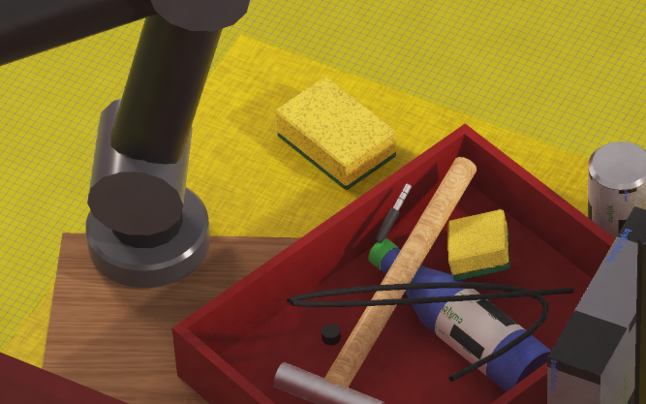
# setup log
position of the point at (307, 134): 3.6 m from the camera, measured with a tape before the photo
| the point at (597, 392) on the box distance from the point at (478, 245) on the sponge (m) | 0.33 |
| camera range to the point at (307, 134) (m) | 3.6 |
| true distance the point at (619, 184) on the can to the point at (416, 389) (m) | 0.25 |
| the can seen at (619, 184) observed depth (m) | 3.45 |
